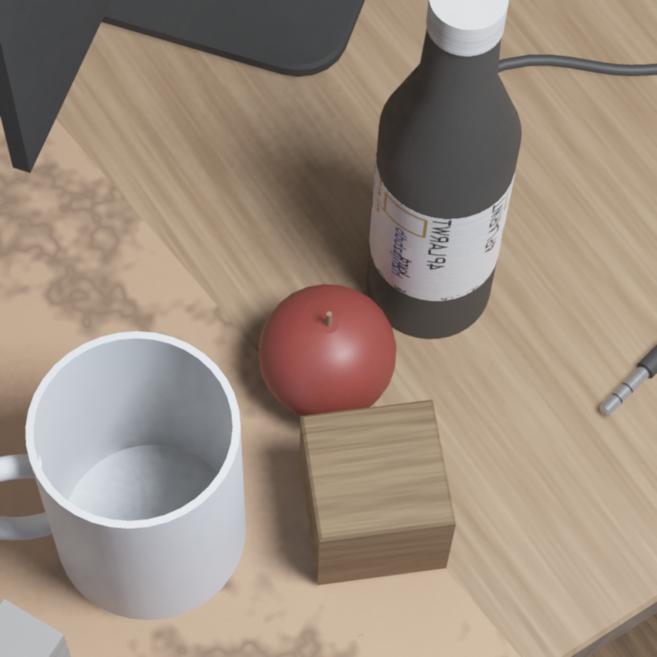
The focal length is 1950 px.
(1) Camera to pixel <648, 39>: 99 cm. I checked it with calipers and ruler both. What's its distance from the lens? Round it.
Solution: 99 cm.
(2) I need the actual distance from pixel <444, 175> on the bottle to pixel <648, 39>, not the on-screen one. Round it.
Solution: 25 cm.
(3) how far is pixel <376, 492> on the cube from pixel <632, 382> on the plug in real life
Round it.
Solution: 15 cm.
